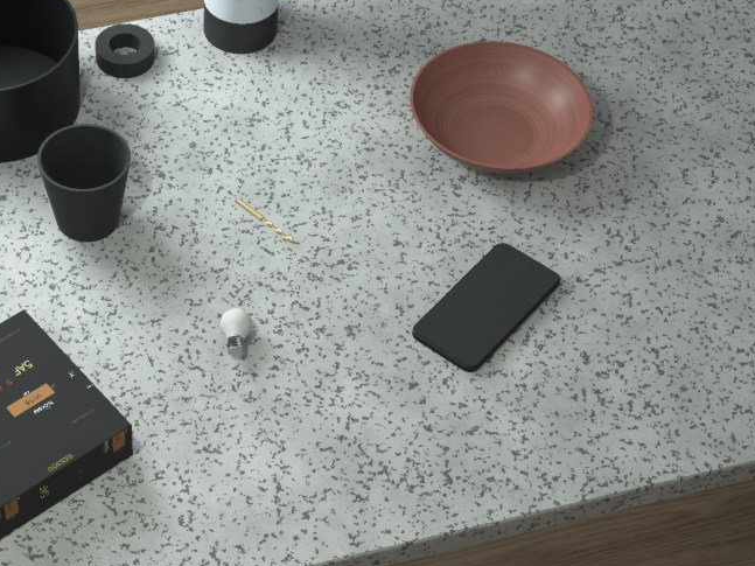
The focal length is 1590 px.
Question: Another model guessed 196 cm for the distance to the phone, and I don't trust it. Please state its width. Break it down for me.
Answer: Distance from the camera ≈ 142.0 cm
Edges: (459, 280), (513, 333)
Size in pixels = √((513 − 459)² + (333 − 280)²) = 76 px
Actual size = distance from the camera × size in pixels ÷ focal length = 142.0 × 76 ÷ 1590 = 6.8 cm
